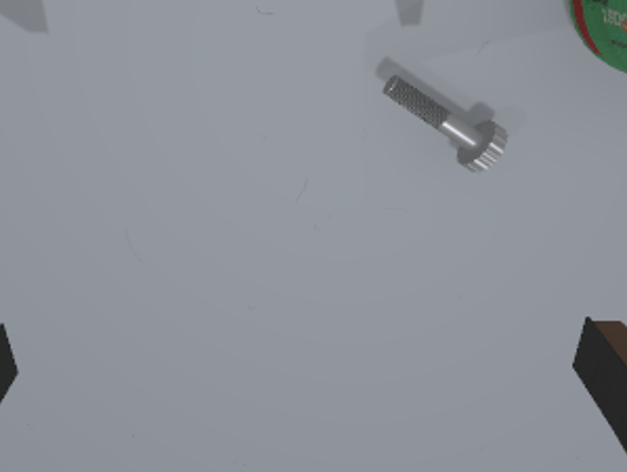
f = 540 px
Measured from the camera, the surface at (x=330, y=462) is 29.9 cm away.
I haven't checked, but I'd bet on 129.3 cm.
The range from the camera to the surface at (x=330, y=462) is 29.9 cm.
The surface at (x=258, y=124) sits 19.9 cm from the camera.
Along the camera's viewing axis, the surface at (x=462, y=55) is 18.9 cm out.
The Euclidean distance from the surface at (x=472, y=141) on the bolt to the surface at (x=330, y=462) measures 19.1 cm.
